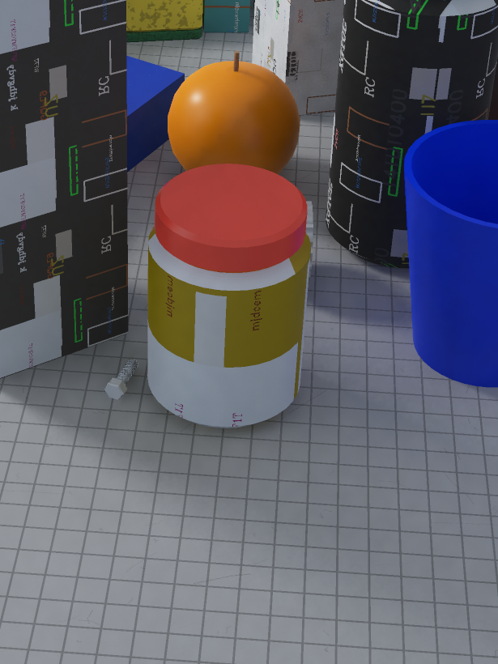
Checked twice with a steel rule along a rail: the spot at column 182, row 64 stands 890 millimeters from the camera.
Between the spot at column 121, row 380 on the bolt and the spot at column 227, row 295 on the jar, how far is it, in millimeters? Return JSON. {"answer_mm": 84}
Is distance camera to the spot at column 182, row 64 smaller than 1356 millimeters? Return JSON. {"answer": true}
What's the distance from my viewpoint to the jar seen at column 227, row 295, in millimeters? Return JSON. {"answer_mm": 586}
